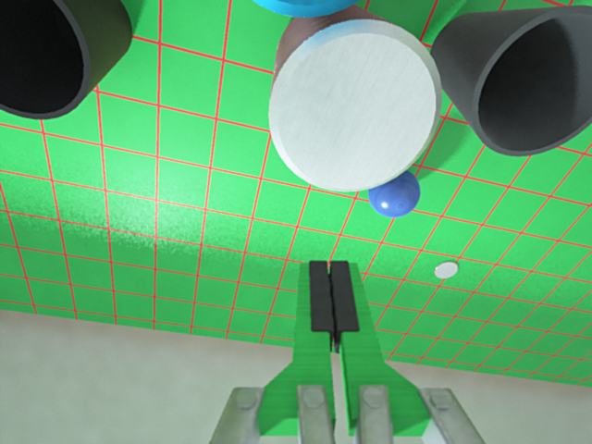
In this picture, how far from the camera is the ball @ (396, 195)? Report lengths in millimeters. 253 millimetres.
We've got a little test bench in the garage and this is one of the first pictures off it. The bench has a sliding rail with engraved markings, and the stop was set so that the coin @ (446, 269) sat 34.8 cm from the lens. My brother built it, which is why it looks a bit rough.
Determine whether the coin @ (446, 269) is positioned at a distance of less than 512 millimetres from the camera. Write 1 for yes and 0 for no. 1
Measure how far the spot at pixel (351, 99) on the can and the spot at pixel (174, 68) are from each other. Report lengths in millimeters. 151 millimetres.
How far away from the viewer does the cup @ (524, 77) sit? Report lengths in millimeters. 207 millimetres.
